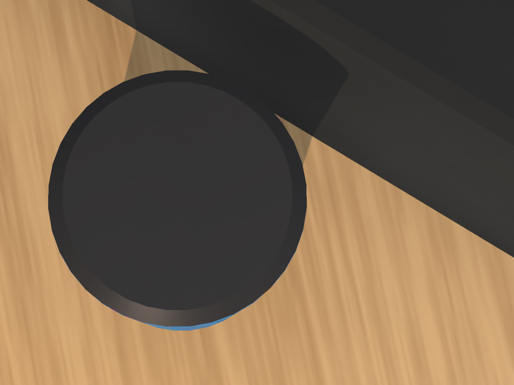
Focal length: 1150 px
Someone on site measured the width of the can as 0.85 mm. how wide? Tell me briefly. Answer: About 65 mm, going by the photo. Is 0.85 mm a typo?
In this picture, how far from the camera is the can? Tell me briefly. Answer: Around 288 mm.
